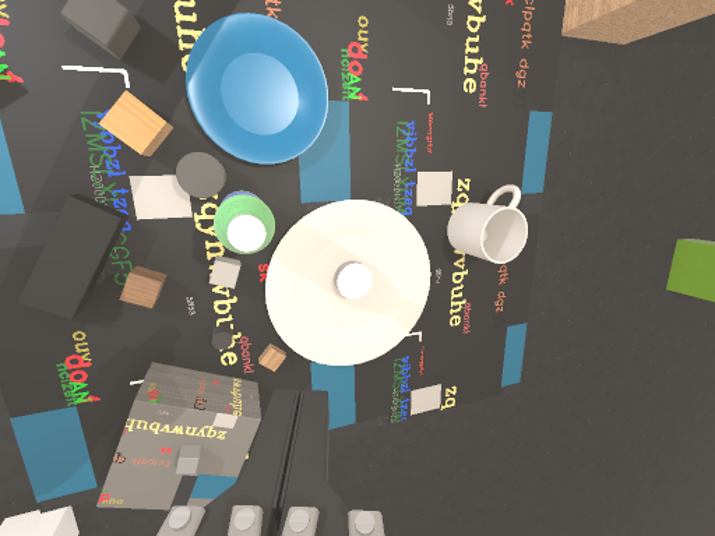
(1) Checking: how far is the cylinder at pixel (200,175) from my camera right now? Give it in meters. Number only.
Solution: 0.384
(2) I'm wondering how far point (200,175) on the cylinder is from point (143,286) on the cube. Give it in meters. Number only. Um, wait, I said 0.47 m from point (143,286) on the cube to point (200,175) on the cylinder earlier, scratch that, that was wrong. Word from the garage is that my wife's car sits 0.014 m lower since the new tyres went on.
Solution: 0.143
